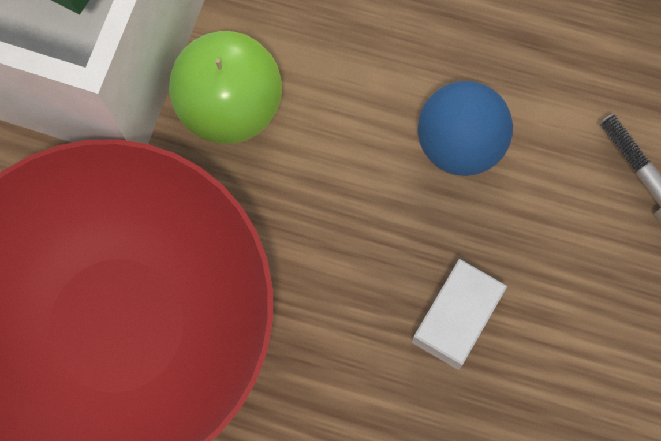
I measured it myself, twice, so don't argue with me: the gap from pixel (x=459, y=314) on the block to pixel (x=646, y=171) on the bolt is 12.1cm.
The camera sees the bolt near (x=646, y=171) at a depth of 55.9cm.
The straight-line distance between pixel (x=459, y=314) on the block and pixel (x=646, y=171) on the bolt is 12.1cm.
